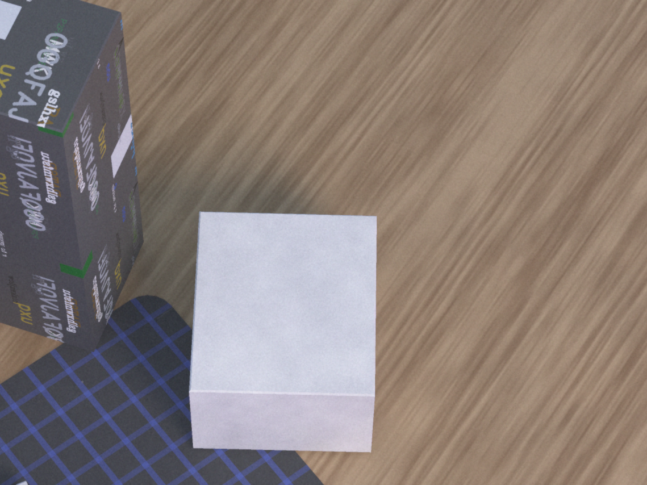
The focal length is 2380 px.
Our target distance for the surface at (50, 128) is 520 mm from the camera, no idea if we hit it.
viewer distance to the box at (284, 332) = 1183 mm
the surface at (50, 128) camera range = 1071 mm
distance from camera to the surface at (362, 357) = 1176 mm
